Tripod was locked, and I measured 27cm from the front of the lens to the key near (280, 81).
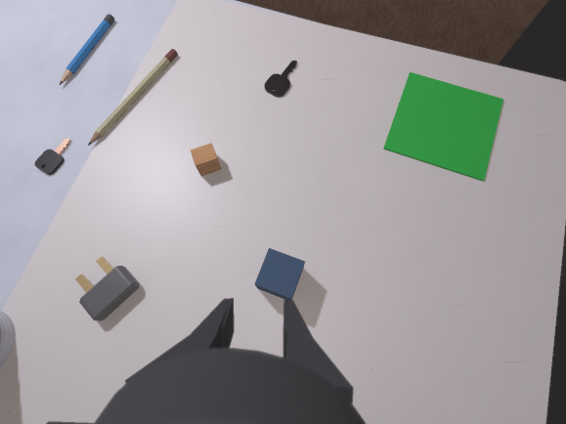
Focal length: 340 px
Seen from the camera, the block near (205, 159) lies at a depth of 23cm.
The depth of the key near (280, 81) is 27cm.
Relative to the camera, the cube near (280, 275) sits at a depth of 20cm.
